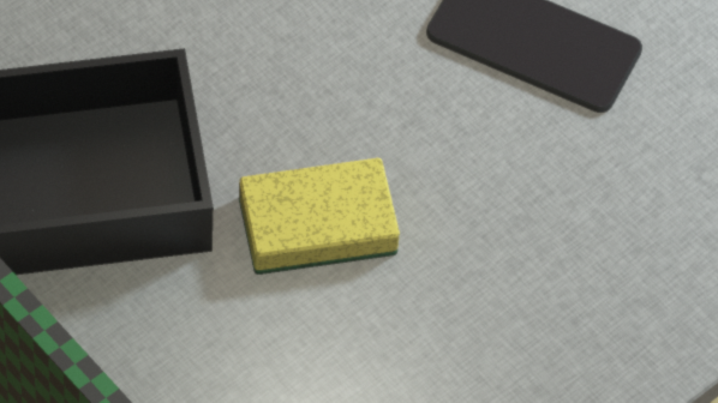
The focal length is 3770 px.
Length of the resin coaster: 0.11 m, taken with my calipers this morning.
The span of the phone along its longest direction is 0.16 m.
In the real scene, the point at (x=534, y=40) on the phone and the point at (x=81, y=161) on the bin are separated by 0.37 m, point to point.
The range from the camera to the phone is 2.93 m.
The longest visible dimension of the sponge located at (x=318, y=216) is 0.11 m.
